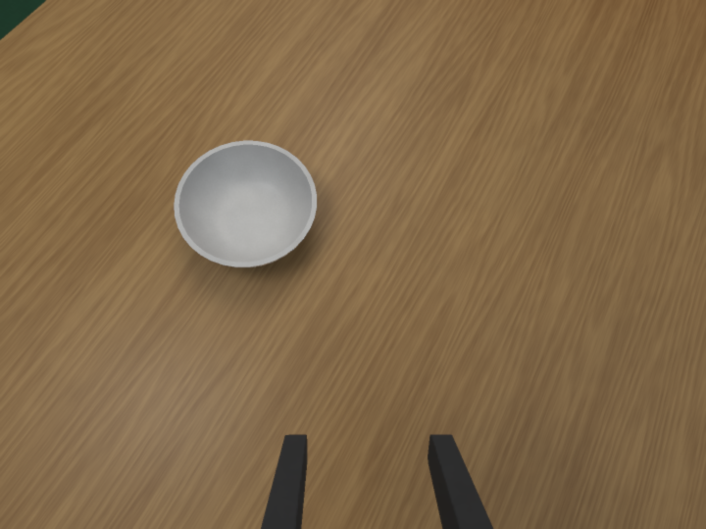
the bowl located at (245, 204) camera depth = 11.1 in
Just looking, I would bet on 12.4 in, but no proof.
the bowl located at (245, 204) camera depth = 11.1 in
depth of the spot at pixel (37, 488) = 8.9 in
